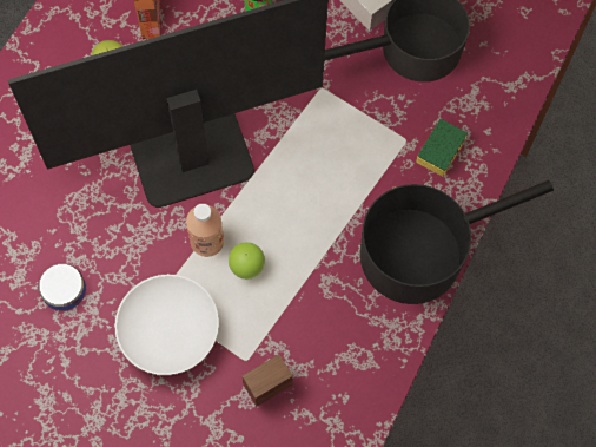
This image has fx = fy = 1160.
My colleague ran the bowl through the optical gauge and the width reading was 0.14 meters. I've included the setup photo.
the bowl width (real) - 0.14 meters
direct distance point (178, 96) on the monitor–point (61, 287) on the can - 0.33 meters
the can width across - 0.06 meters
